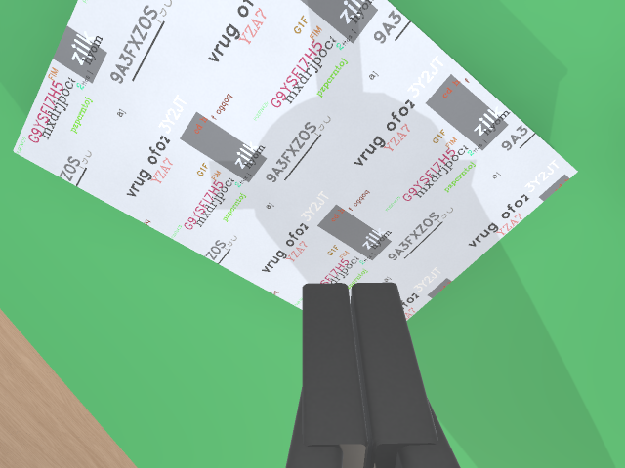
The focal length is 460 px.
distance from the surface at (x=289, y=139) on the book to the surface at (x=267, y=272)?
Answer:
61 millimetres
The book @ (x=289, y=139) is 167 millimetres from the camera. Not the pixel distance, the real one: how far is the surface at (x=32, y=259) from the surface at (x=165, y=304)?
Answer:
65 millimetres
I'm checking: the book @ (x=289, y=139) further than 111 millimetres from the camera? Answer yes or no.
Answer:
yes
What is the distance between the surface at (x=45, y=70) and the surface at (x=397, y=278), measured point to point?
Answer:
162 millimetres
